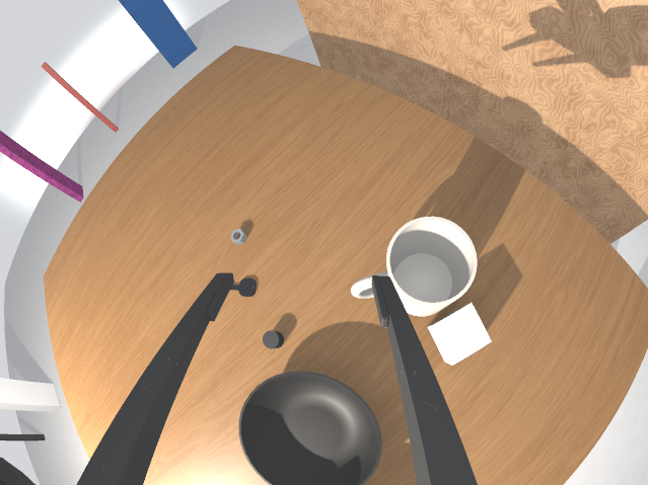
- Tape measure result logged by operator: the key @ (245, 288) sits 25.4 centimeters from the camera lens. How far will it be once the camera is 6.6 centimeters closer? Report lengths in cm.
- 18.8 centimeters
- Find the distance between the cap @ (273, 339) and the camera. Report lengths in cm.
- 22 centimeters
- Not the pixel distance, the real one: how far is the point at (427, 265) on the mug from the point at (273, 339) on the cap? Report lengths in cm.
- 14.5 centimeters
